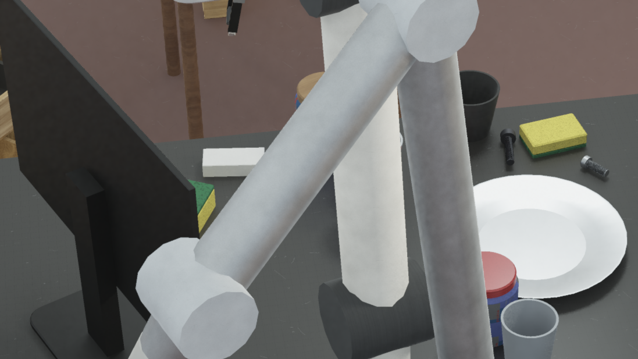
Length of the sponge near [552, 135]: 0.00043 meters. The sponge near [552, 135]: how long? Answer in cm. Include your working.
0.00043 meters can't be right, so I'll go by the picture.
Distance from the camera: about 298.2 cm
Opposite edges: (523, 142), (583, 129)
Size in pixels = sqrt((583 - 523)^2 + (142 - 129)^2) = 61 px
Focal length: about 2040 px
Actual size = distance from the camera * size in pixels / focal length = 298.2 * 61 / 2040 = 8.9 cm
